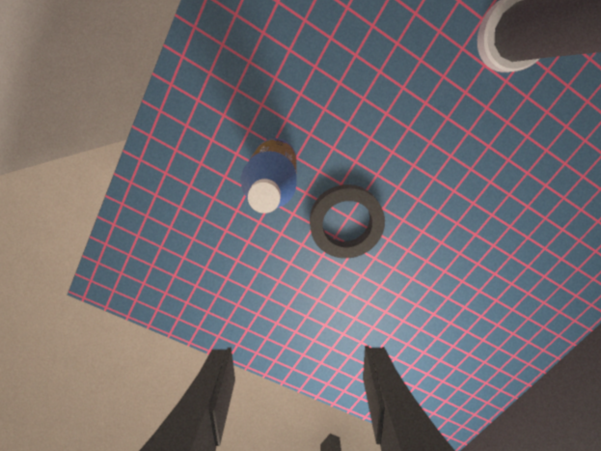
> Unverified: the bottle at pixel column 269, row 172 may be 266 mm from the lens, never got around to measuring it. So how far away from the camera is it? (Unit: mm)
335 mm
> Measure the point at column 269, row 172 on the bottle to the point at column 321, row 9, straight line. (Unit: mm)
244 mm
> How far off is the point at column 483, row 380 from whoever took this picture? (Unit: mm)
659 mm
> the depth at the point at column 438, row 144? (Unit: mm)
486 mm
